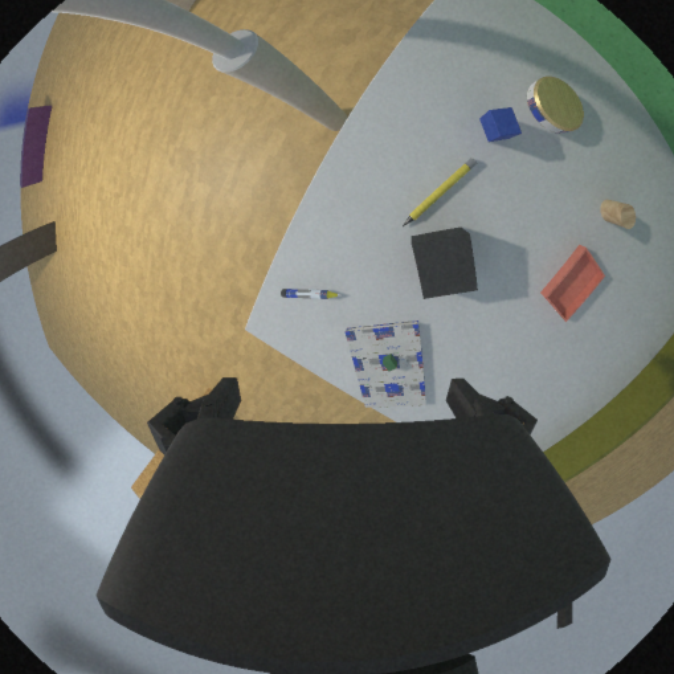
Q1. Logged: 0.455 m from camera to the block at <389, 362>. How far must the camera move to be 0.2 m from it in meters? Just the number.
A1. 0.255

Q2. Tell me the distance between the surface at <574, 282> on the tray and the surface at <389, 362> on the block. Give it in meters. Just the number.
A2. 0.357

